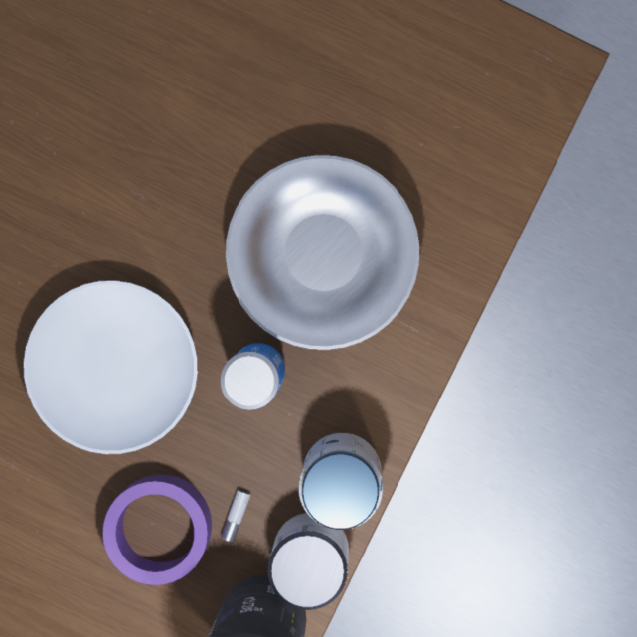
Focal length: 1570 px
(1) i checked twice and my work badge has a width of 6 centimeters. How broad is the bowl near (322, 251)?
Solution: 19 centimeters
